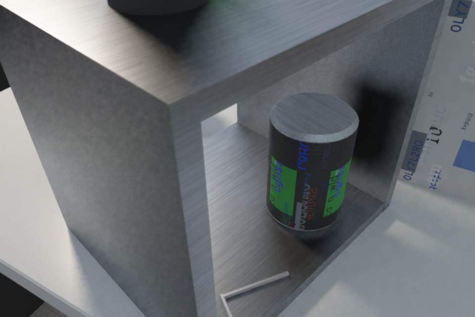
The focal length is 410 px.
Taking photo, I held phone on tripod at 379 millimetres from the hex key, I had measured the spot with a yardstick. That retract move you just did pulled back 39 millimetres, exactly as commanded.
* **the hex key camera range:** 379 millimetres
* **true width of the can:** 80 millimetres
